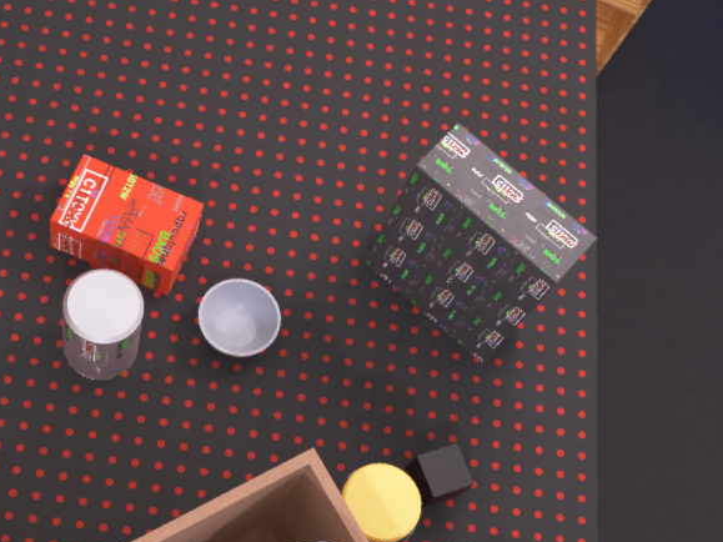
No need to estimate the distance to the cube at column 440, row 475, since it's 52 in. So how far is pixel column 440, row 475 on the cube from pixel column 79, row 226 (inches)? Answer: 18.3
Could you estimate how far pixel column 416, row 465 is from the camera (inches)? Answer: 52.5
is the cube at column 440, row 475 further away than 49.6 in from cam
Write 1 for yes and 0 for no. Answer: 1
